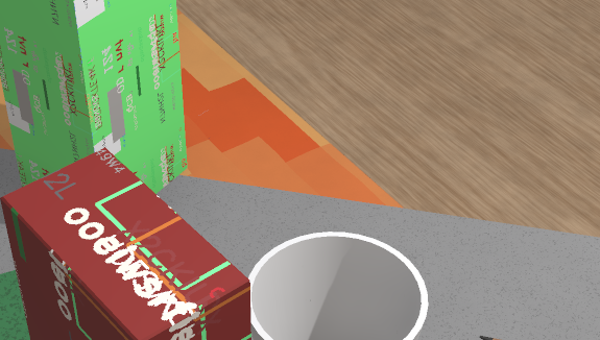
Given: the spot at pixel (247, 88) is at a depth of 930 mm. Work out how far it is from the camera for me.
930 mm
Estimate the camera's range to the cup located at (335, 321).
roughly 694 mm
